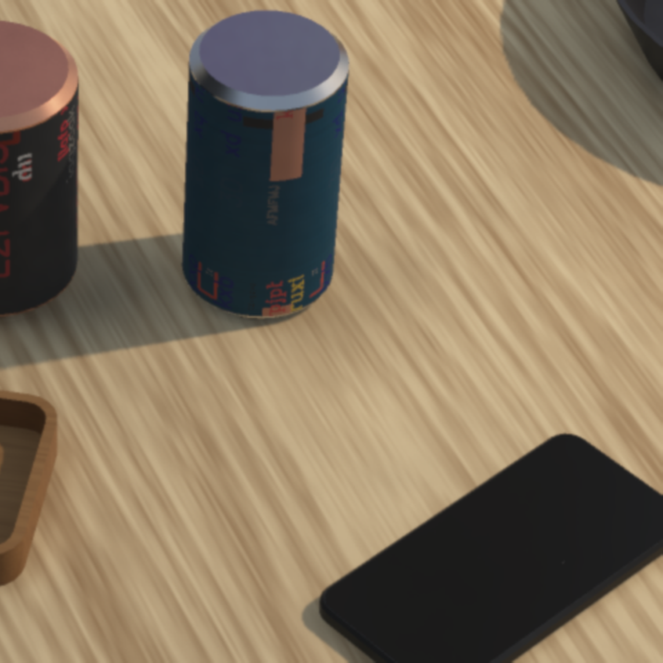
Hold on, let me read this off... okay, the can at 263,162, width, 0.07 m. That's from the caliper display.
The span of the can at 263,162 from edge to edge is 0.07 m.
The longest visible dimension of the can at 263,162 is 0.14 m.
